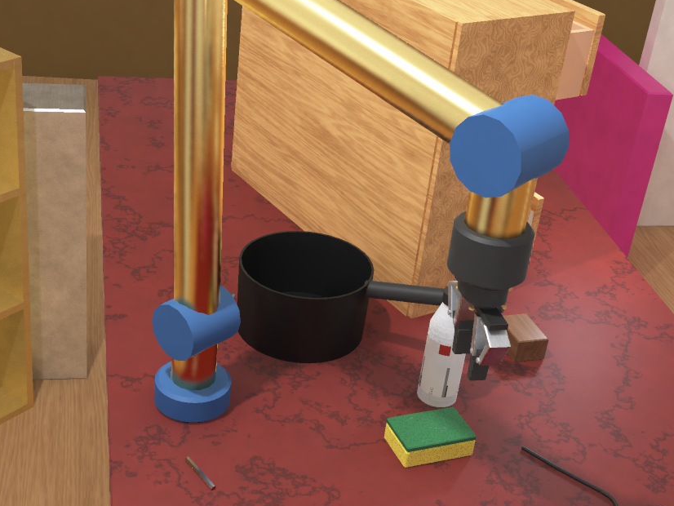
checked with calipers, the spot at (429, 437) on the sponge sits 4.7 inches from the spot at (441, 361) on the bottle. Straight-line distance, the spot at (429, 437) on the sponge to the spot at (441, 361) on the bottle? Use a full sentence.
The direct distance between the spot at (429, 437) on the sponge and the spot at (441, 361) on the bottle works out to 4.7 inches.
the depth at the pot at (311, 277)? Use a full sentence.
The pot at (311, 277) has a depth from the camera of 67.5 inches.
